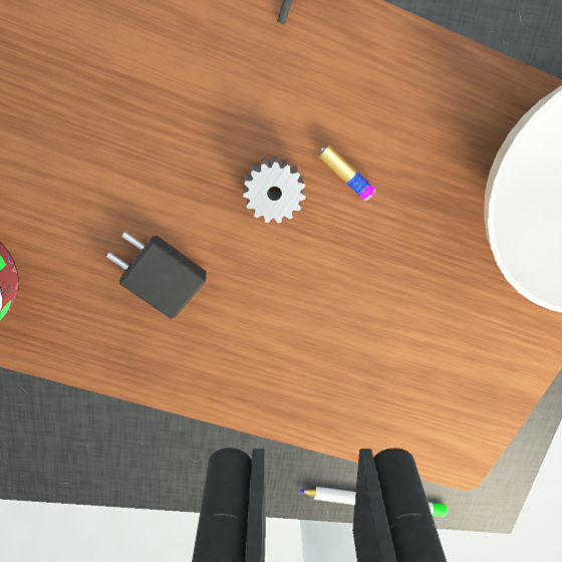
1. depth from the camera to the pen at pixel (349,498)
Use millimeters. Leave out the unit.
462
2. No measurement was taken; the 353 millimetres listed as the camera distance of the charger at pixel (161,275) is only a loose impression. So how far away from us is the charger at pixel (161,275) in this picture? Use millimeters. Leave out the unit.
357
